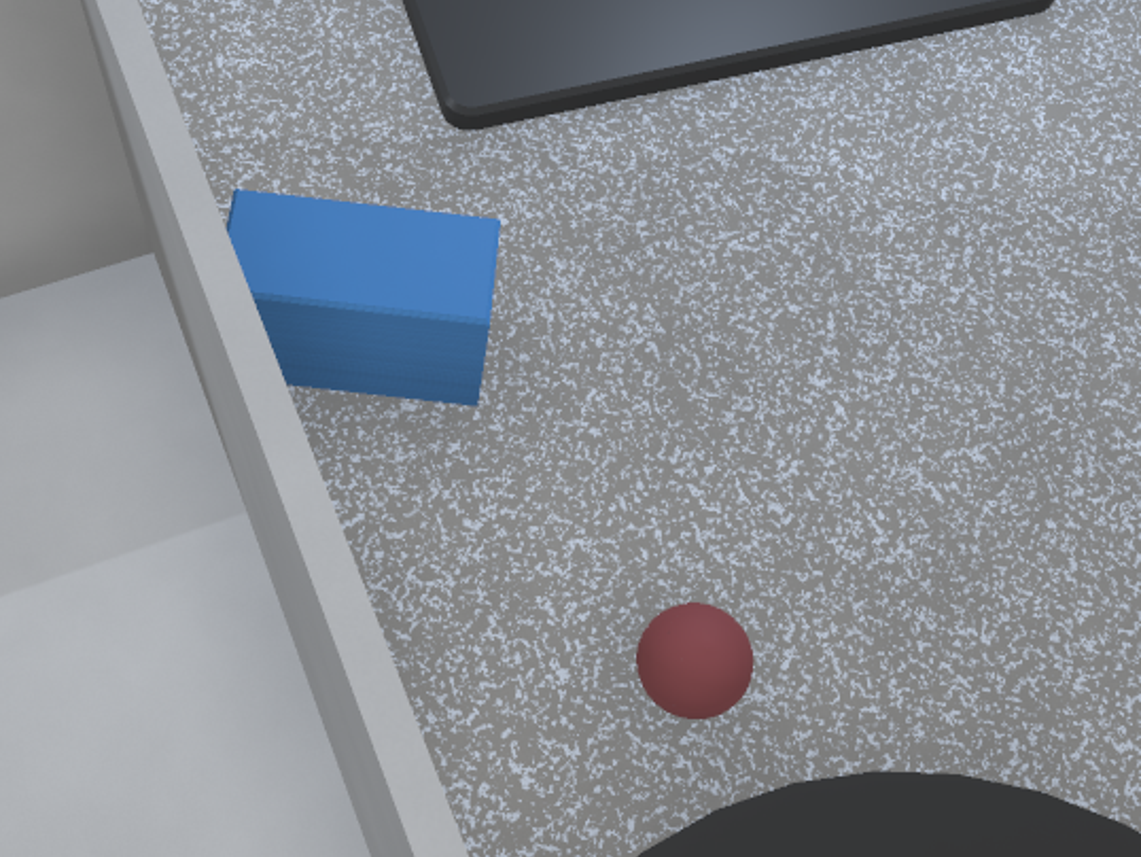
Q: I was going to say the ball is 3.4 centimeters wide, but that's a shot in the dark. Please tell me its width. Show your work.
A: Depth ≈ 35.6 cm
Endpoints: (637, 660), (751, 660)
Span in the image = 751 - 637 = 114 px
Focal length ≈ 1330 px
Real span = depth · span in the image / focal length = 35.6 · 114 / 1330 = 3.1 cm
